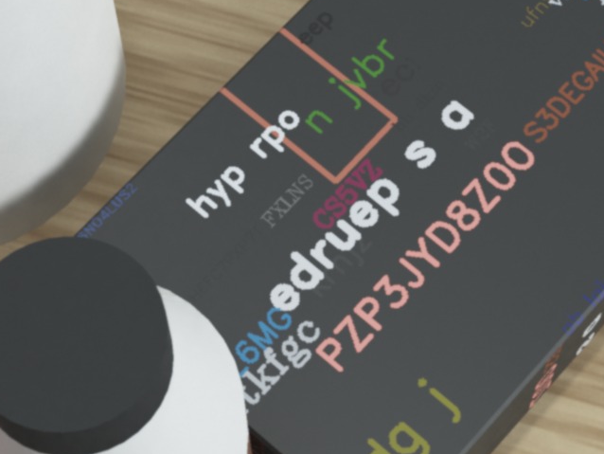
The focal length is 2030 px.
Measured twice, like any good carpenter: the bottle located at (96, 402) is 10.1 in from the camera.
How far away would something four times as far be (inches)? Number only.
40.4

